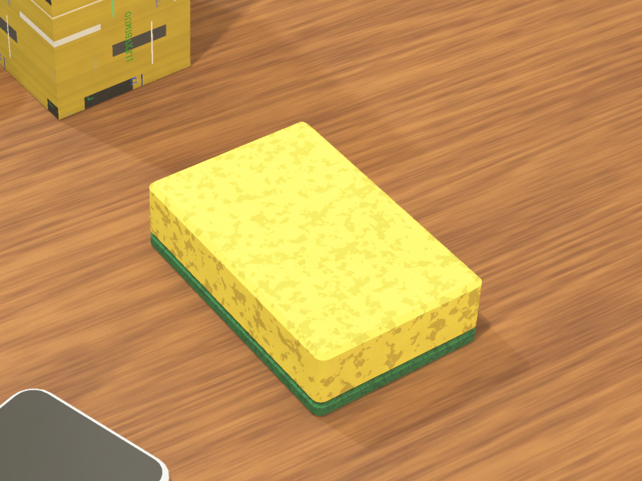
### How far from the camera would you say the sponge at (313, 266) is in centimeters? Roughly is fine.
The depth is 69 centimeters.

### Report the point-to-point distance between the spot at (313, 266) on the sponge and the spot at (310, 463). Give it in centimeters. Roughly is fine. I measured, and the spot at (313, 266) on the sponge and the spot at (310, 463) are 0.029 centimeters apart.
I think there's been a mix-up: it looks like 7 centimeters, not 0.029 centimeters.

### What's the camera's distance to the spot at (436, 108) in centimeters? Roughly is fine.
The depth is 81 centimeters.

